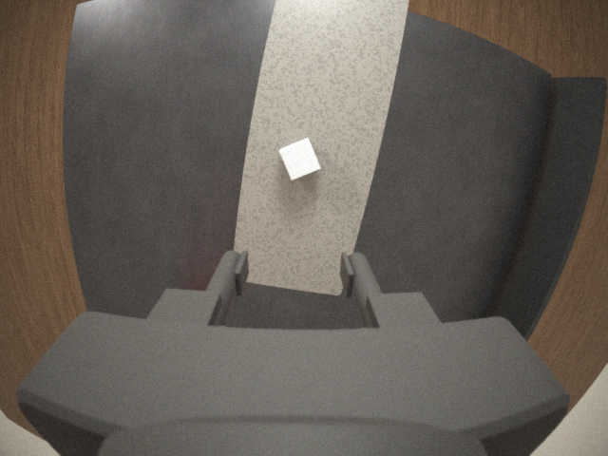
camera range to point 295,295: 531mm
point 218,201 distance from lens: 464mm
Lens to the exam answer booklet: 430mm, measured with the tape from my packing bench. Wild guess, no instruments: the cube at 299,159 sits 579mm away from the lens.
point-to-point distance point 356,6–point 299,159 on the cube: 261mm
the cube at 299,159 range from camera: 400mm
